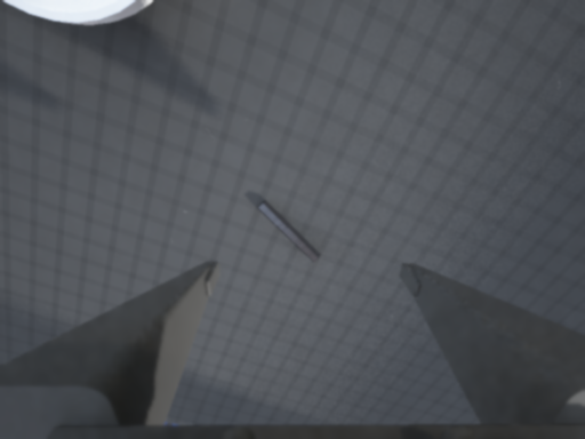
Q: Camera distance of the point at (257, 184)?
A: 15.6 centimeters
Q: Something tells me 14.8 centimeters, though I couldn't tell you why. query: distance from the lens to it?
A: 15.6 centimeters
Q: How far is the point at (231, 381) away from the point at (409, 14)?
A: 29.4 centimeters
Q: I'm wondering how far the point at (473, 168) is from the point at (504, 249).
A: 6.8 centimeters
